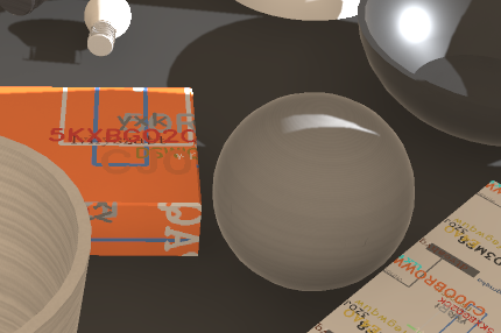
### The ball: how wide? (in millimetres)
64 mm.

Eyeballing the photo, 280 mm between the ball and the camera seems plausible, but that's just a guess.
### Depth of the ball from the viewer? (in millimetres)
308 mm.

